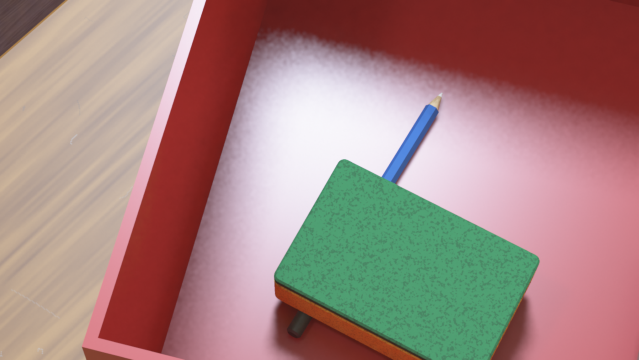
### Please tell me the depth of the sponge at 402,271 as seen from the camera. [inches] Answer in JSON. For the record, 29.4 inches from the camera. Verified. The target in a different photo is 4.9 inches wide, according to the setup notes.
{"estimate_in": 29.4}

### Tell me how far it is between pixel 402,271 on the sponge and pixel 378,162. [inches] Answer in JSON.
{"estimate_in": 3.3}

